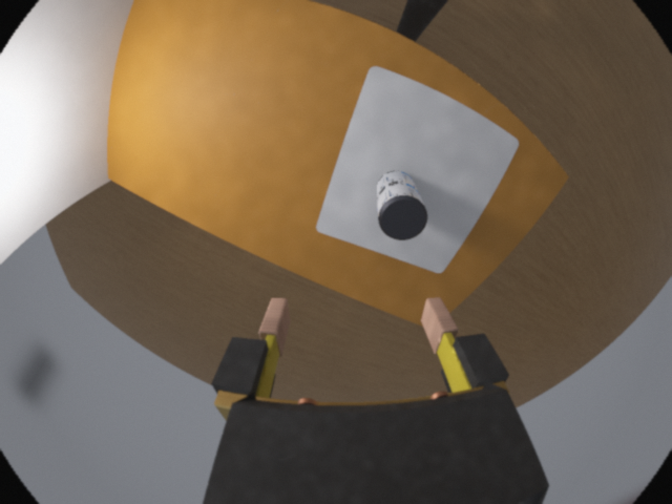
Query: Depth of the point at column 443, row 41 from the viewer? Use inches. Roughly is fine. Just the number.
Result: 28
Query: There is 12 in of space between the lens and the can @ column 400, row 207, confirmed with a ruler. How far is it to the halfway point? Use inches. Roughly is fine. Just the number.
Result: 6
